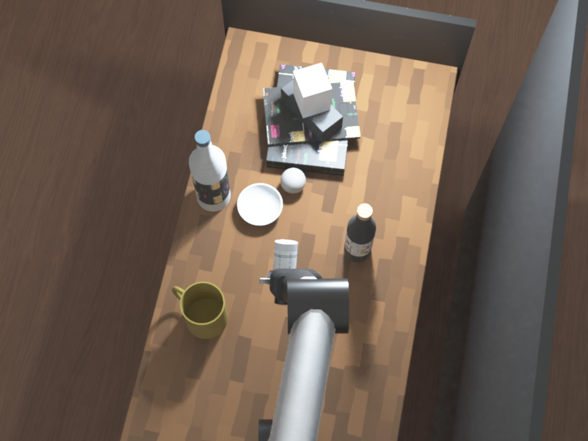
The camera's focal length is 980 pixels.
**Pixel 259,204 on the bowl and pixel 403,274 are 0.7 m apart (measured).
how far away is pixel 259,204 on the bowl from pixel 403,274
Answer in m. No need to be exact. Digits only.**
0.7

